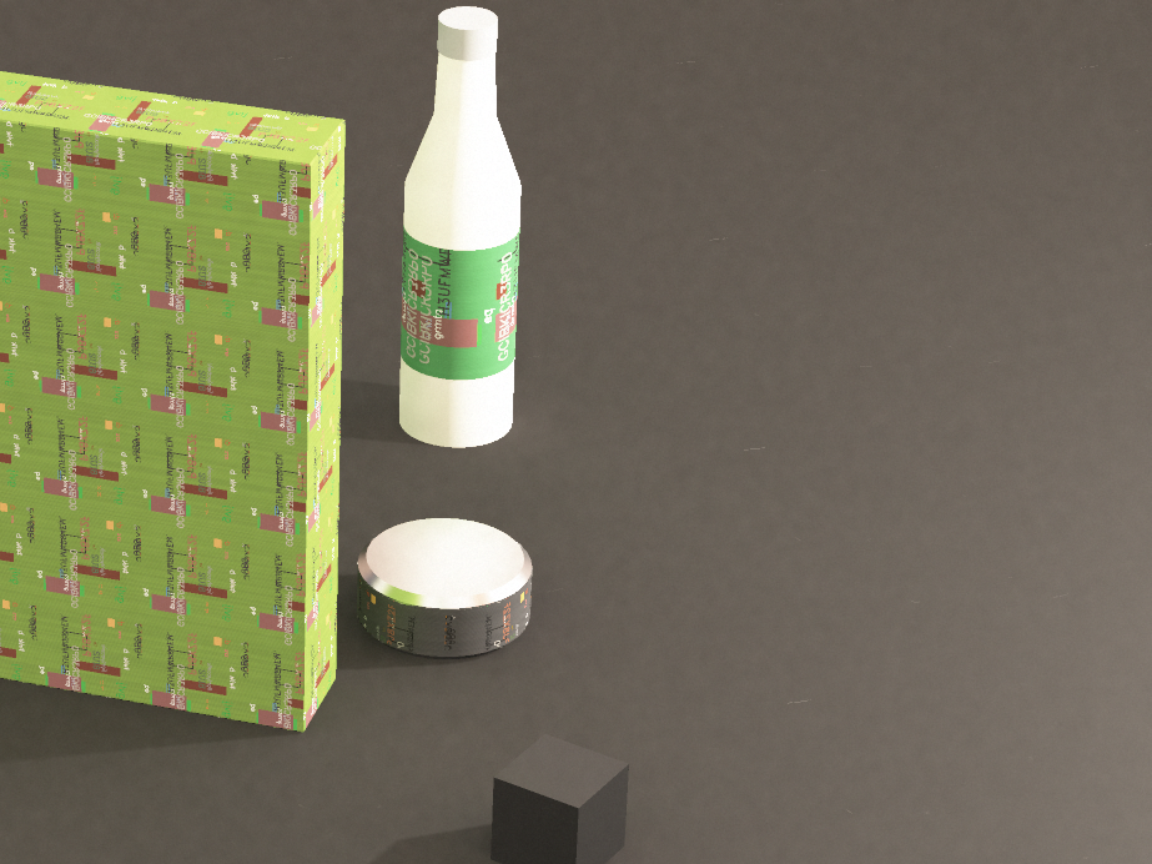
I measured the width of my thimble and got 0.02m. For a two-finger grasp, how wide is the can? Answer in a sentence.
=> Edge to edge, the can spans 0.08m.
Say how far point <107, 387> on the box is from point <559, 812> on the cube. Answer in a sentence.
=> As the crow flies, point <107, 387> on the box to point <559, 812> on the cube is 0.29m.
